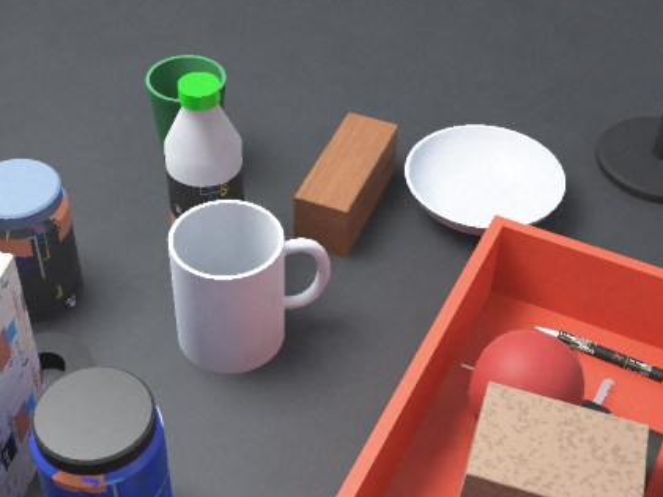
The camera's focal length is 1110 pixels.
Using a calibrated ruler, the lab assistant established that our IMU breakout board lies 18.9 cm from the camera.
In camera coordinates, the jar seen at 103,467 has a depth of 63.9 cm.
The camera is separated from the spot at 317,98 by 109.5 cm.
